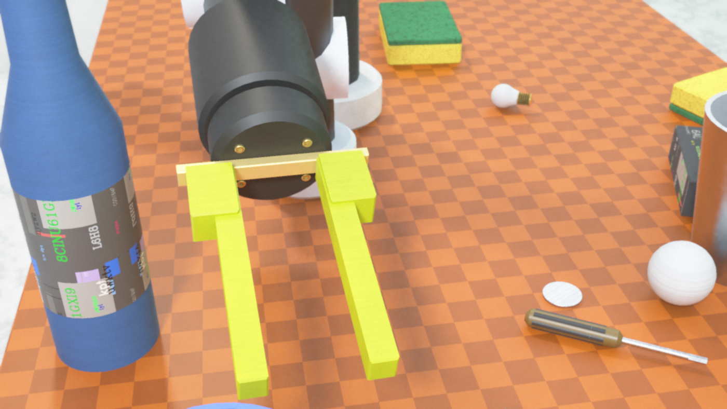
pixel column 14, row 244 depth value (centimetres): 214.9
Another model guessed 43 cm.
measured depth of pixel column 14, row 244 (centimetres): 214.9
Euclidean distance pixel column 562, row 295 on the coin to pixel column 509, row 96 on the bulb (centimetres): 26.5
